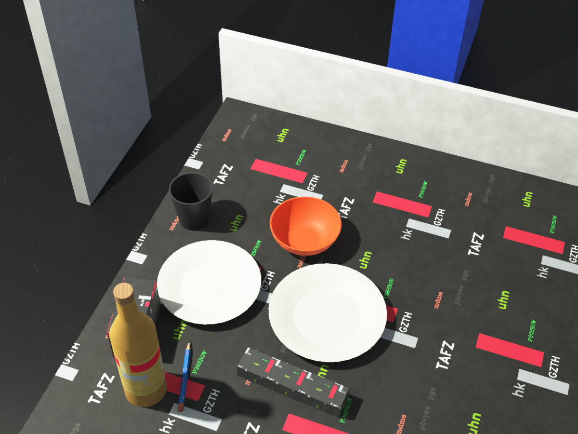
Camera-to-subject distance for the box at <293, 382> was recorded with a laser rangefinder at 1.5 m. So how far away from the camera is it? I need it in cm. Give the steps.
Depth ≈ 150.0 cm, as given
Answer: 150.0 cm
